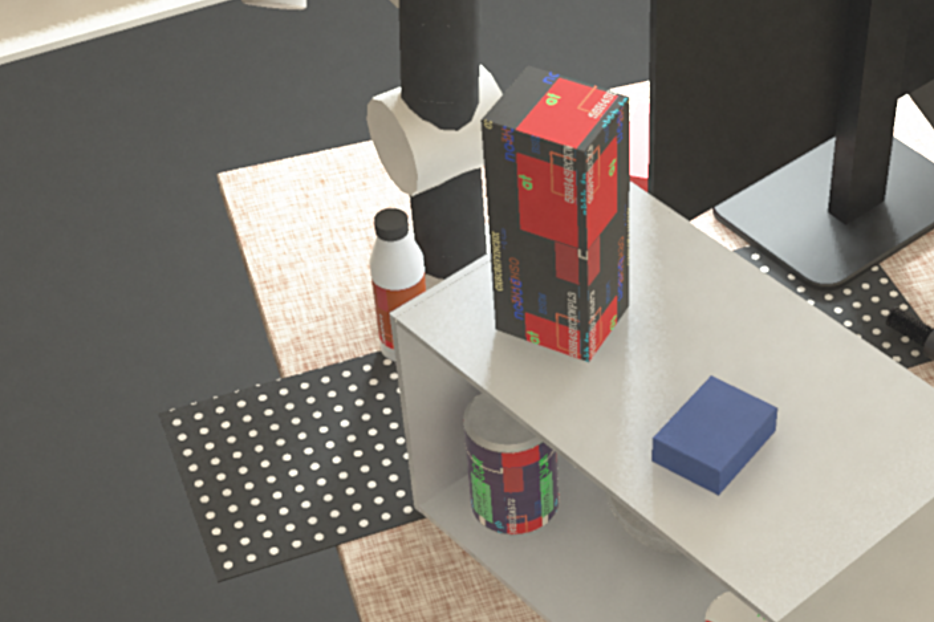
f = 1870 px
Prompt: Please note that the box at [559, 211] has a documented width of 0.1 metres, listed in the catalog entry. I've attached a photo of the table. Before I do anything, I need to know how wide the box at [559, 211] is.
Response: 0.1 metres

